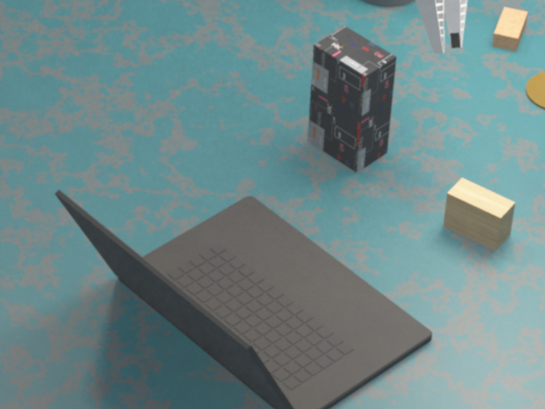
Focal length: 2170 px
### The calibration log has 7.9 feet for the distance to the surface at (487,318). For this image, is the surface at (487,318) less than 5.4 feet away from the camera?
no

